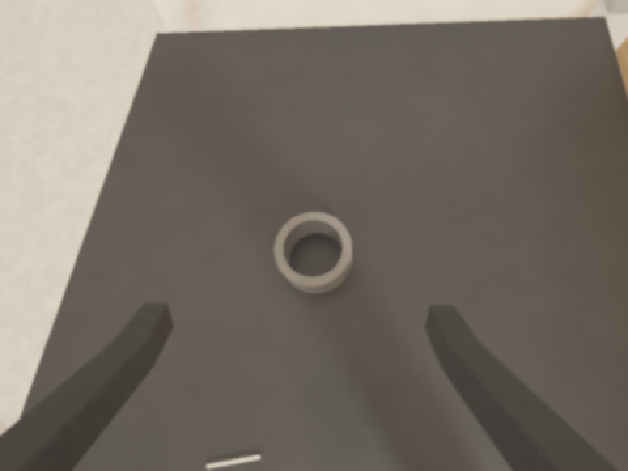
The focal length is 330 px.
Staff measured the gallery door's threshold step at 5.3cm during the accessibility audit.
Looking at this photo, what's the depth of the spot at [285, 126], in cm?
Roughly 54.4 cm

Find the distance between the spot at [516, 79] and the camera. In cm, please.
Roughly 52.7 cm

